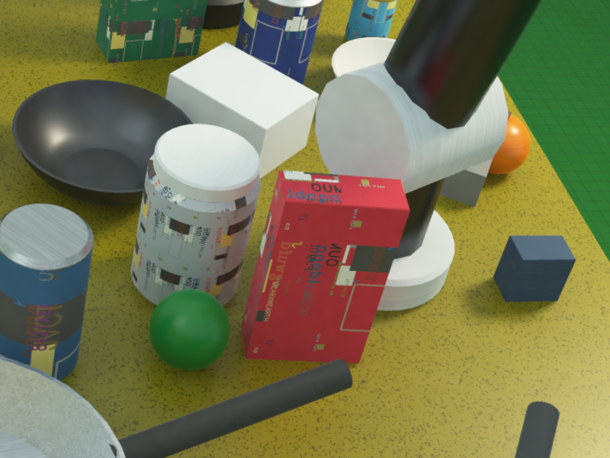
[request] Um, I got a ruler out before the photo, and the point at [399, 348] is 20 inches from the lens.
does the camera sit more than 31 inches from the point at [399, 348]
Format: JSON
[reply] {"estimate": false}
